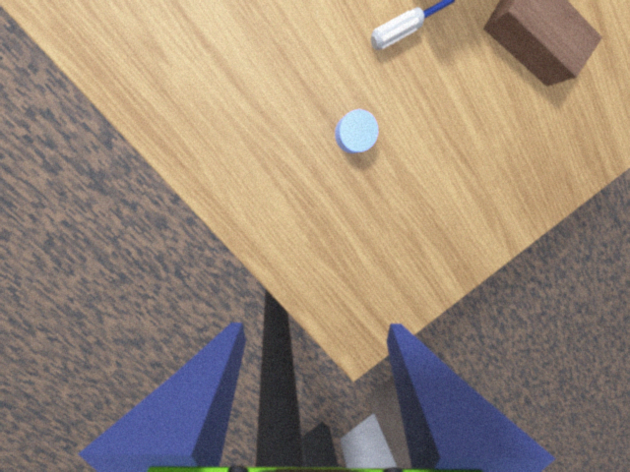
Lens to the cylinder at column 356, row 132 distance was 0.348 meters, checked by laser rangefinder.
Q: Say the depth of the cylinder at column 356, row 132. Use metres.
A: 0.348 meters
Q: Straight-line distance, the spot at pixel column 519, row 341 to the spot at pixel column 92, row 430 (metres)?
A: approximately 2.815 meters
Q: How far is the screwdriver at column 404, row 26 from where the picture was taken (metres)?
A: approximately 0.333 meters
